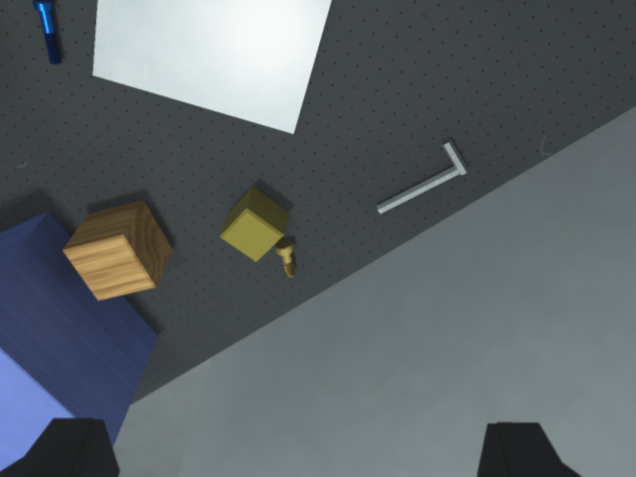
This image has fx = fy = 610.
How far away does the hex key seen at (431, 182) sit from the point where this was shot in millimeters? 340
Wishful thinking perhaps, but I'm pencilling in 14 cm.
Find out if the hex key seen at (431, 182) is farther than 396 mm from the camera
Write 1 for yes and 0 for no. 0
